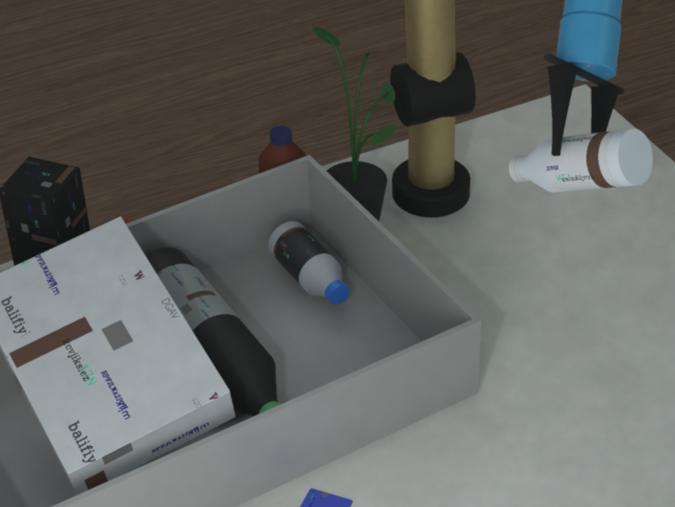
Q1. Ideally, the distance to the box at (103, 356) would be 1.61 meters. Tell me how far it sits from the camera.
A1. About 1.72 meters

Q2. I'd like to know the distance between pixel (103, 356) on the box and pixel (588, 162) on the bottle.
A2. About 0.58 meters

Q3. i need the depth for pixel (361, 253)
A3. About 2.01 meters

